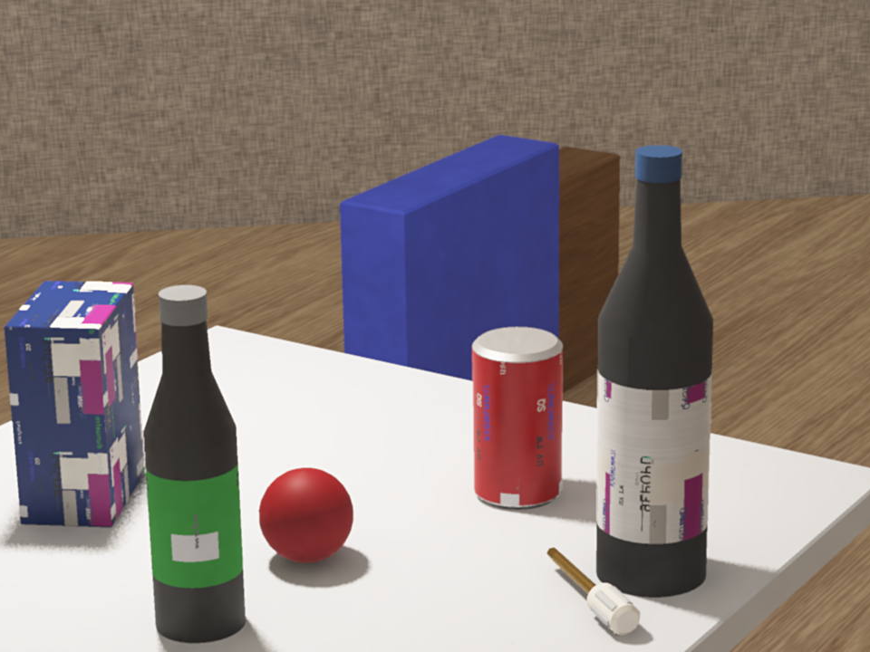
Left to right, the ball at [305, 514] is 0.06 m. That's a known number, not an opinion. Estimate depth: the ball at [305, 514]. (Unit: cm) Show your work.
Actual size ≈ 6.0 cm (your figure)
Edge pixels: (272, 548), (339, 481)
Size in pixels = √((339 - 272)² + (548 - 481)²) = 95 px
Focal length ≈ 2270 px
Depth = focal length × actual size / size in pixels = 2270 × 6.0 / 95 = 143.4 cm
